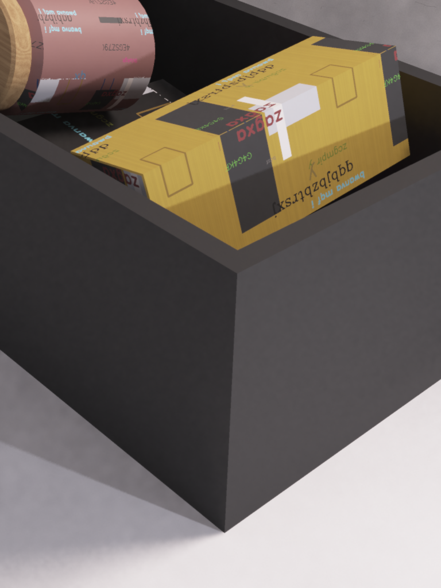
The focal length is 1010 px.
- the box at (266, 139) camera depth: 56.8 cm
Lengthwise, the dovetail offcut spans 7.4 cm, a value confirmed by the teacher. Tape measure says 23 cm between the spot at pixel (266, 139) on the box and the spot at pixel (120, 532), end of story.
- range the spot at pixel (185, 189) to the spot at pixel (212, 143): 2.8 cm
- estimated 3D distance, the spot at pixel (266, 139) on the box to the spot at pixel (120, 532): 23 cm
